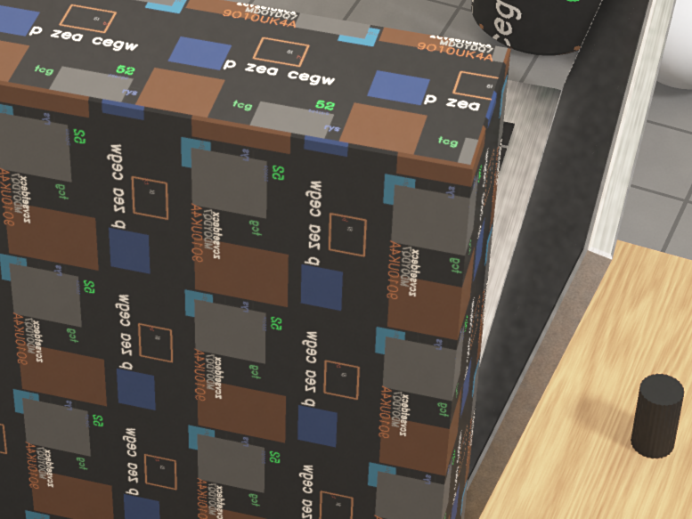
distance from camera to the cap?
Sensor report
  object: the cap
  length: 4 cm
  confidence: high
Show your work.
Physical size = 4.0 cm (your figure)
Endpoints: (650, 457), (664, 375)
Size in pixels = √((664 - 650)² + (457 - 375)²) = 83 px
Focal length ≈ 2160 px
Distance = focal length × physical size / size in pixels = 2160 × 4.0 / 83 = 104.1 cm
